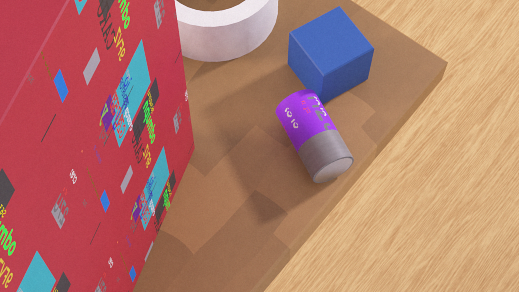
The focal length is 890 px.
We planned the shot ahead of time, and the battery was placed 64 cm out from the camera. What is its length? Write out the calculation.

Depth = 64.0 cm (as stated)
Edge pixels: (291, 94), (337, 176)
Size in the image = √((337 − 291)² + (176 − 94)²) = 94 px
True size = depth × size in the image ÷ focal length = 64.0 × 94 ÷ 890 = 6.8 cm
